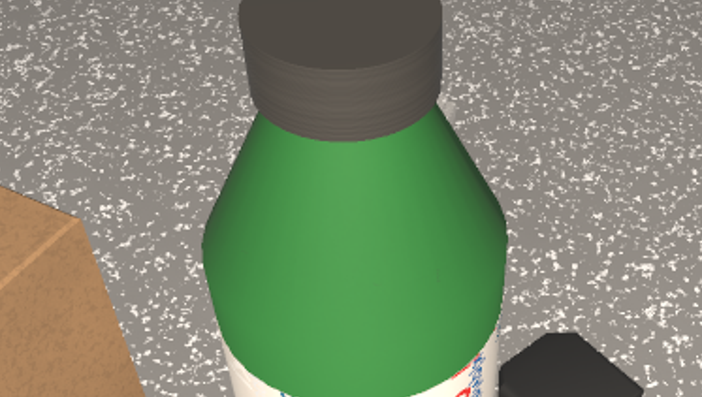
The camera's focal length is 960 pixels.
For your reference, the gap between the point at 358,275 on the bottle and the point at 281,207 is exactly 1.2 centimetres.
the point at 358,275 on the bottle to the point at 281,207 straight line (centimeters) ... 1.2
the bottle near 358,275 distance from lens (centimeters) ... 11.5
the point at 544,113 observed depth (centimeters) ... 27.8
